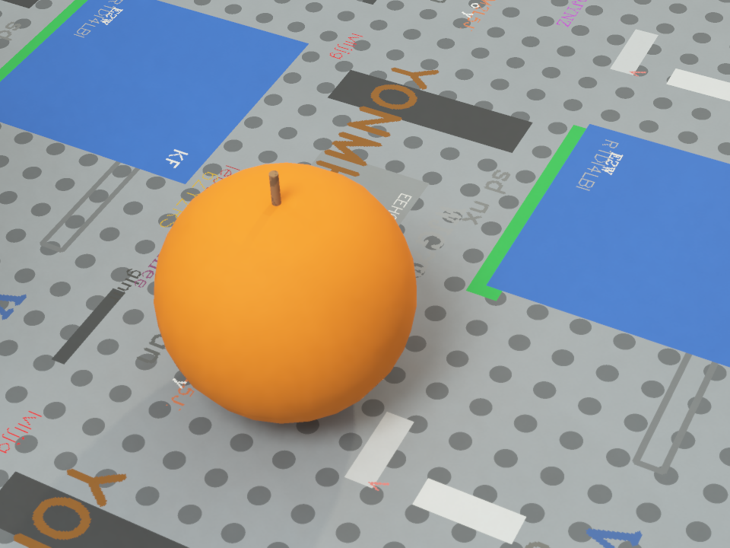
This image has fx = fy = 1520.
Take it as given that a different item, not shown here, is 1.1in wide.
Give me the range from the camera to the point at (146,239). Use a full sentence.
The camera is separated from the point at (146,239) by 19.1in.
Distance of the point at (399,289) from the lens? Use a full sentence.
The camera is separated from the point at (399,289) by 15.8in.
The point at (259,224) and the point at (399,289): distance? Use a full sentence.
Taking depth into account, the point at (259,224) and the point at (399,289) are 1.6in apart.
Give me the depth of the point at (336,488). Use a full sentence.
The point at (336,488) is at a depth of 16.3in.
